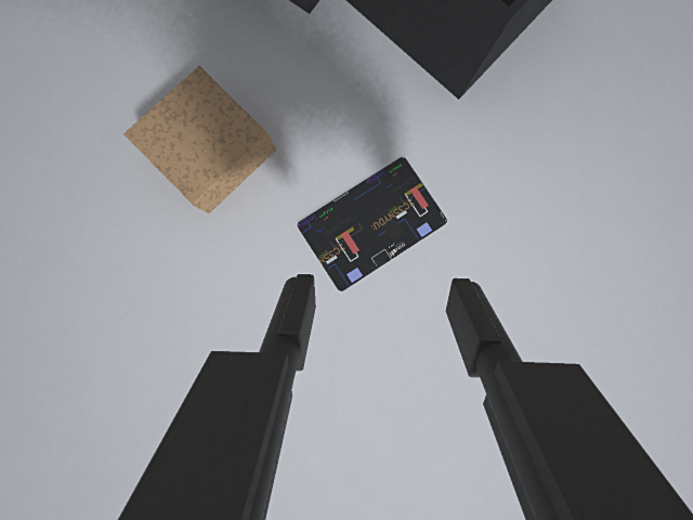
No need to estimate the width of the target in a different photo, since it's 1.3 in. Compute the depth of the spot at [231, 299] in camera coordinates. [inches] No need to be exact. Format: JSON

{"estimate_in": 8}

